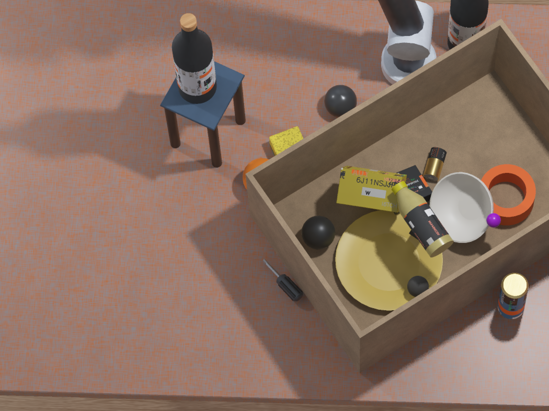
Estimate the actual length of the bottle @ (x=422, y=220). roughly 16 cm
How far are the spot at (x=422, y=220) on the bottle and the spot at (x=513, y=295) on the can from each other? roughly 23 cm
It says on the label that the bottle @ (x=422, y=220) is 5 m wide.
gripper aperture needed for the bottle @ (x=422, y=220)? It looks closer to 5 cm, so I'd double-check that 5 m.
